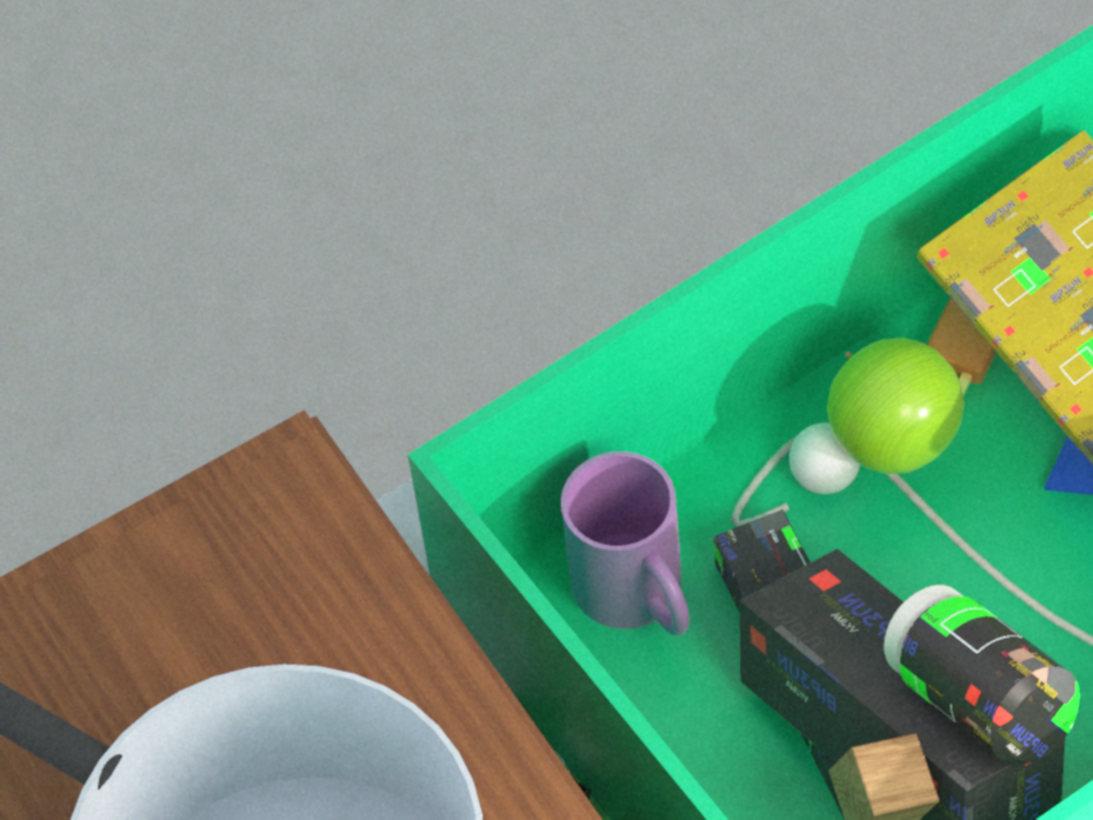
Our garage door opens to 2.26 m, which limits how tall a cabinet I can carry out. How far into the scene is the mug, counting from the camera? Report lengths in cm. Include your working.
Real span ≈ 10.9 cm
Endpoints: (612, 452), (632, 627)
Apparent span = √((632 - 612)² + (627 - 452)²) = 176 px
Focal length ≈ 4090 px
Distance from the camera = focal length × real span / apparent span = 4090 × 10.9 / 176 = 253.3 cm
